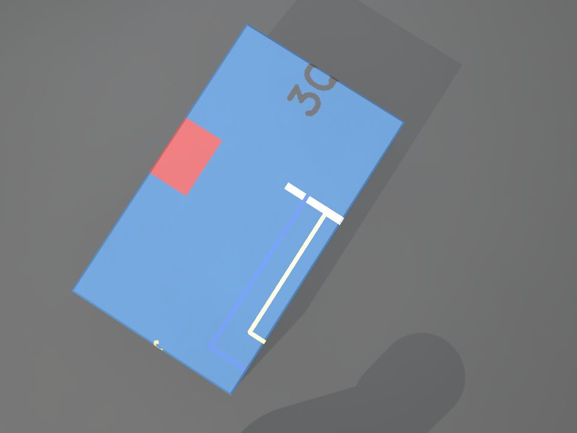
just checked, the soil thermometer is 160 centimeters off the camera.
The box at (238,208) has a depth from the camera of 32.6 centimeters.
